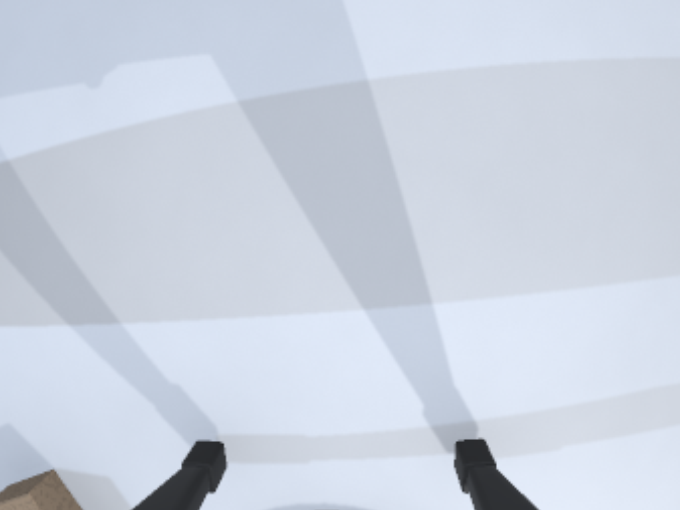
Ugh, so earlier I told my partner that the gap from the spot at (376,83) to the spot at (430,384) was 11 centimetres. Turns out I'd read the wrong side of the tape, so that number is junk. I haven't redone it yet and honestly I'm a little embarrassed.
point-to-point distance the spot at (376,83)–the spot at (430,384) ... 9 centimetres
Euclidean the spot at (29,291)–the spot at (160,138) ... 7.2 centimetres
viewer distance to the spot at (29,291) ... 15 centimetres
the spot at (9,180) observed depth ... 14.5 centimetres
